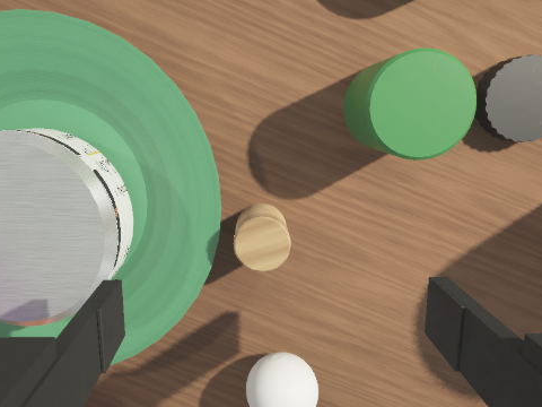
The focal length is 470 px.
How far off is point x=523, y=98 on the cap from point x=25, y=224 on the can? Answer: 0.219 m
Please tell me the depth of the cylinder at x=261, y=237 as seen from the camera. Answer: 0.2 m
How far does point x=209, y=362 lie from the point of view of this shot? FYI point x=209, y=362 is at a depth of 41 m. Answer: It looks closer to 0.244 m, so I'd double-check that 41 m.
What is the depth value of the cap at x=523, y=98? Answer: 0.211 m
